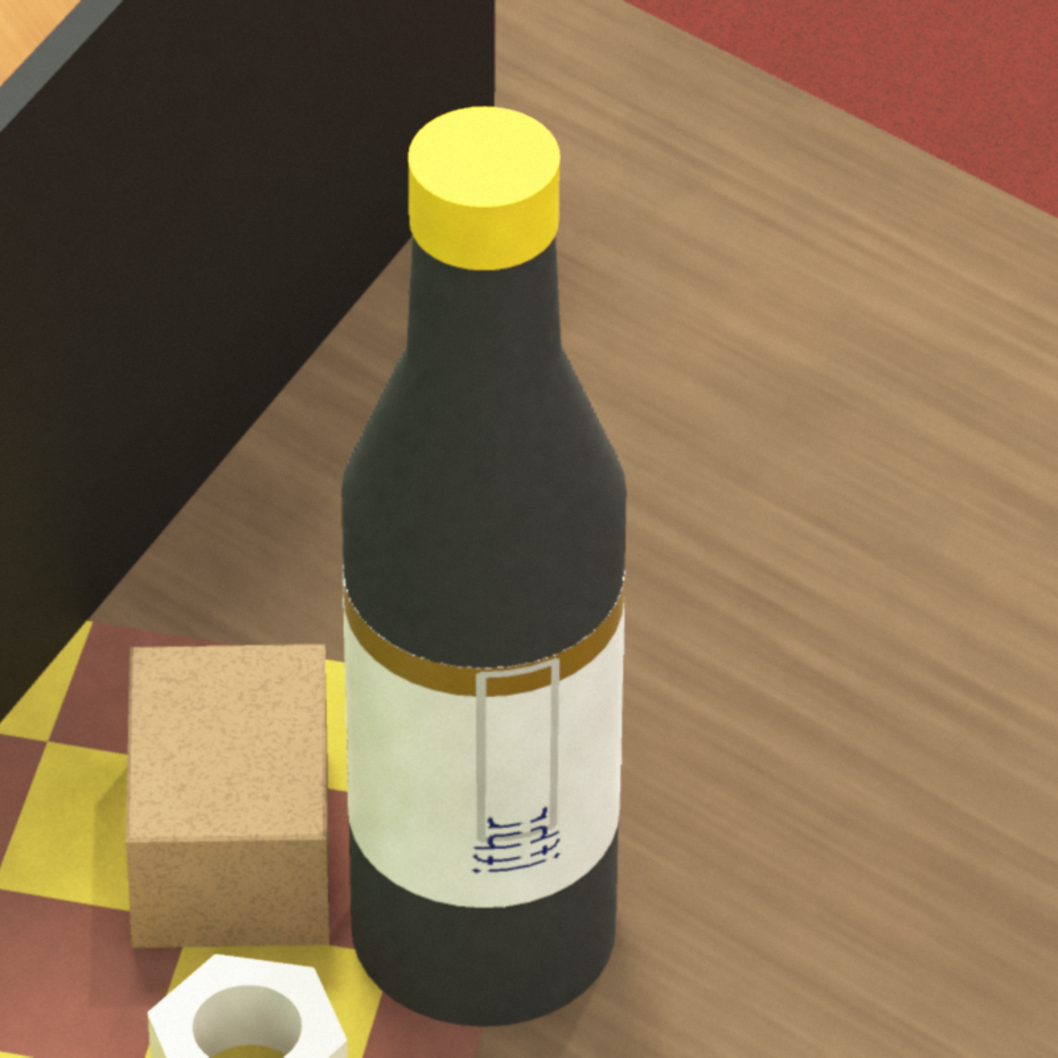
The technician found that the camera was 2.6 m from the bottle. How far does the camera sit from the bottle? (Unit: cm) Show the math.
Distance ≈ 260.0 cm (as stated)
No estimate is needed, so the answer is 260.0 cm.
